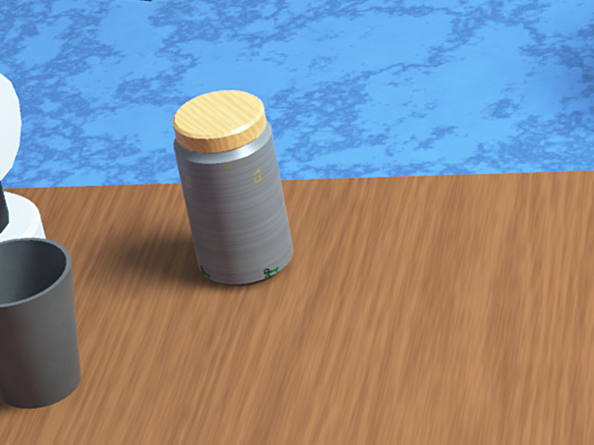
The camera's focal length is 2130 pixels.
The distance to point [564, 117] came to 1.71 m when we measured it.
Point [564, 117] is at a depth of 1.71 m.
